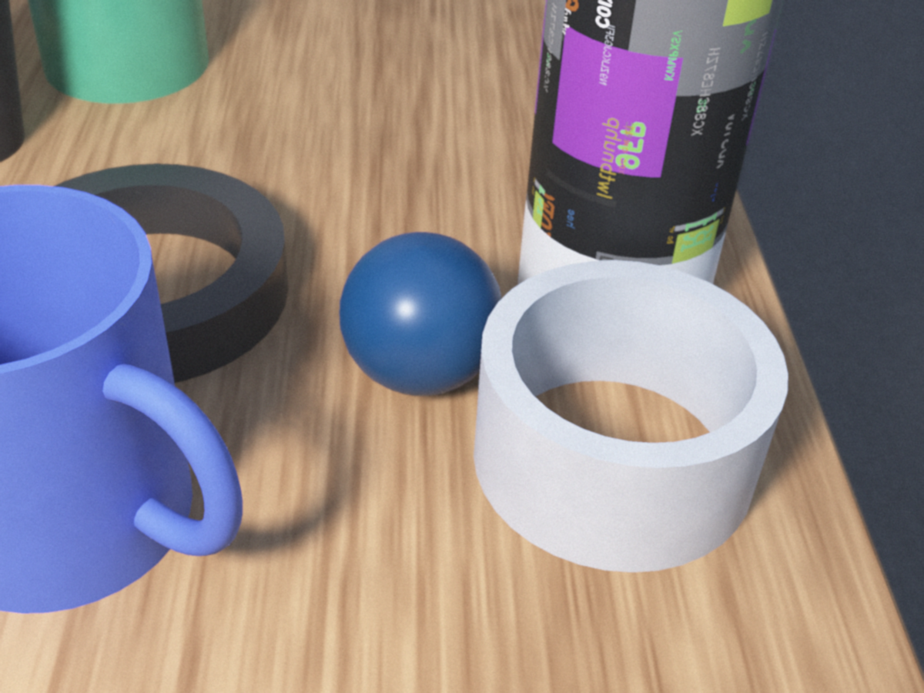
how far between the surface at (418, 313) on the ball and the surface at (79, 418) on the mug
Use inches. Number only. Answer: 4.6
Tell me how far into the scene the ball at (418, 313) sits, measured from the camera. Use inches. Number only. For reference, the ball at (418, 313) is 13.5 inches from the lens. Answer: 13.5
